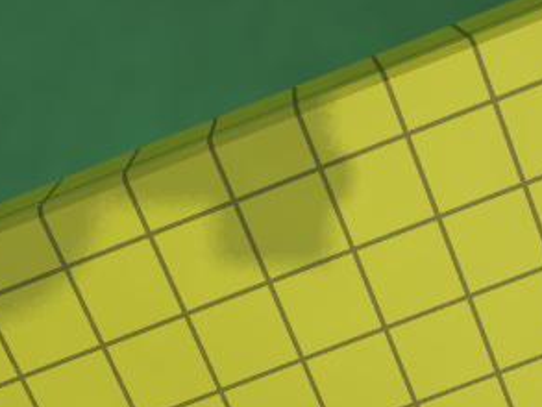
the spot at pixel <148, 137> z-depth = 103.6 centimeters.
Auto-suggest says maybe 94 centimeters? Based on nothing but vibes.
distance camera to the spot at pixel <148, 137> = 103.6 centimeters.
